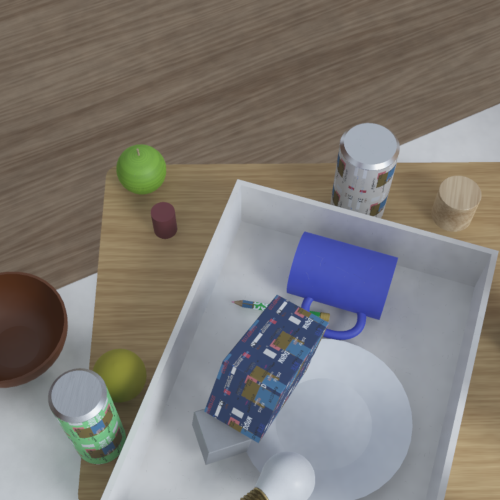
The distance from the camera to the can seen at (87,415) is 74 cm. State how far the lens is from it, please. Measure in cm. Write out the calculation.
Distance from the camera = 74.0 cm (from the question)
There's nothing to calculate: the depth is 74.0 cm.
